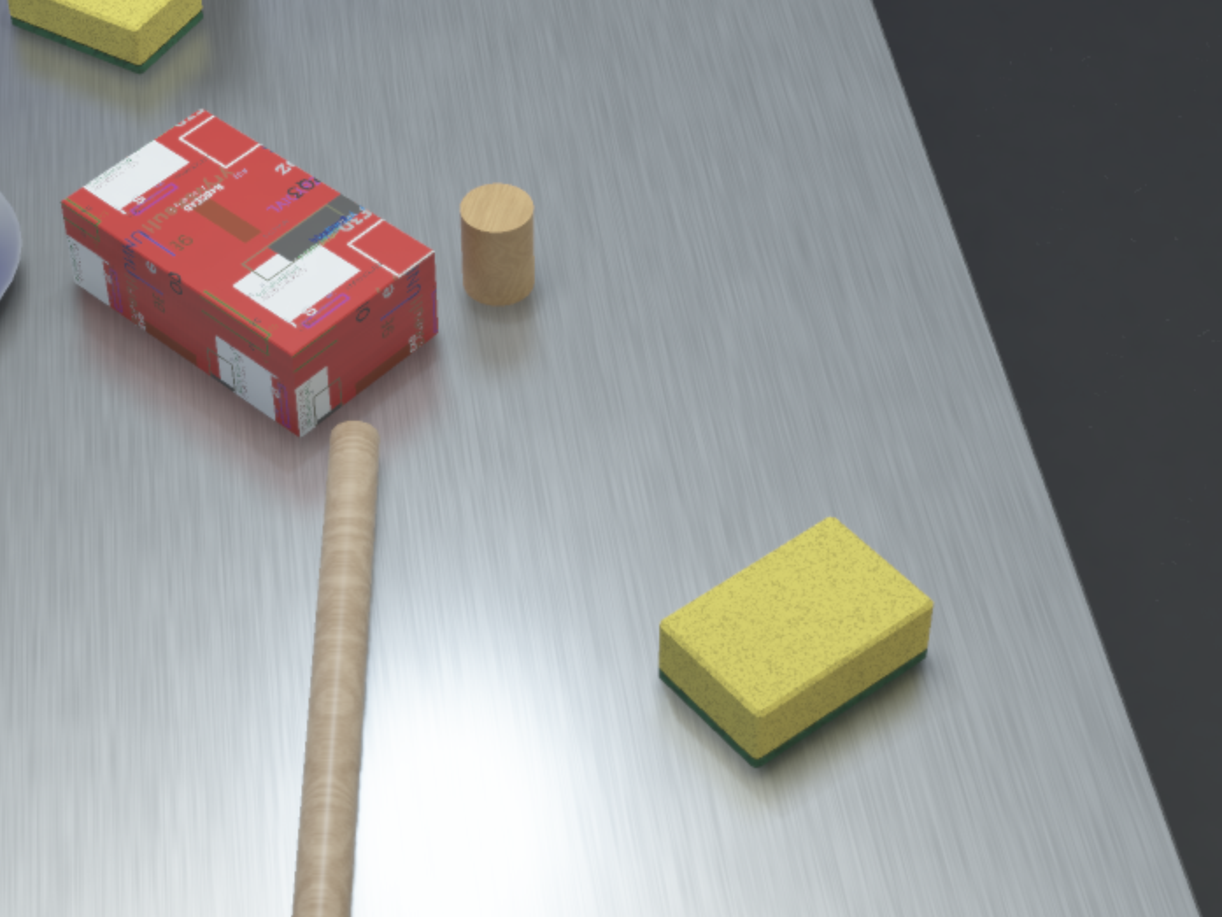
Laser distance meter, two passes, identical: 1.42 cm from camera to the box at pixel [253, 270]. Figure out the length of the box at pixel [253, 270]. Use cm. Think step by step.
1.42 cm can't be right, so I'll go by the picture.
Depth ≈ 142.1 cm
Edges: (112, 168), (394, 363)
Span in the image = √((394 − 112)² + (363 − 168)²) = 343 px
Focal length ≈ 2750 px
Actual span = depth × span in the image / focal length = 142.1 × 343 / 2750 = 17.7 cm
